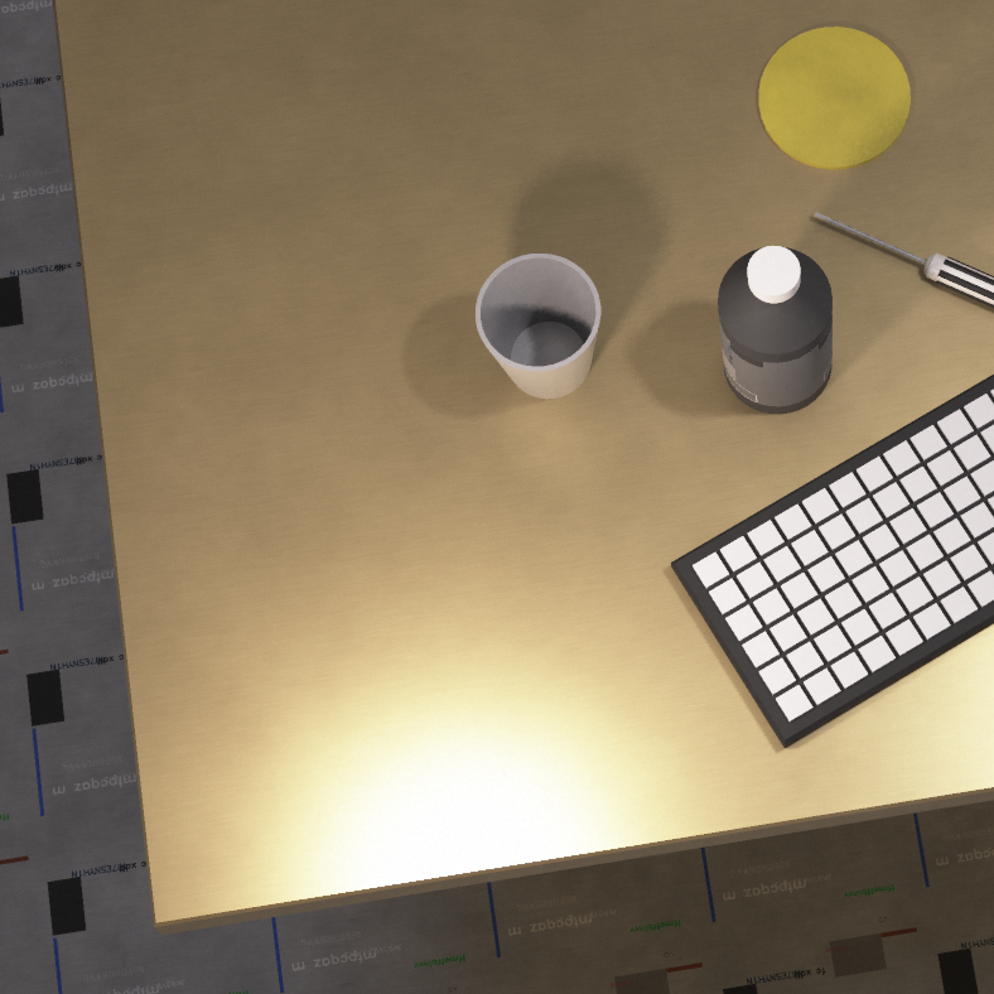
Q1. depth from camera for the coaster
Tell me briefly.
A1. The camera is separated from the coaster by 2.18 m.

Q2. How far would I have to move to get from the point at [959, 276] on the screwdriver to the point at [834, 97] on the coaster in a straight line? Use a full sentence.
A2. A string stretched from the point at [959, 276] on the screwdriver to the point at [834, 97] on the coaster would measure 0.15 m.

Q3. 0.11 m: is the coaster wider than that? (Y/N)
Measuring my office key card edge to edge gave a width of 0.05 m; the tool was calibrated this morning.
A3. N.

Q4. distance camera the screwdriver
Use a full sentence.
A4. The screwdriver has a depth from the camera of 2.13 m.

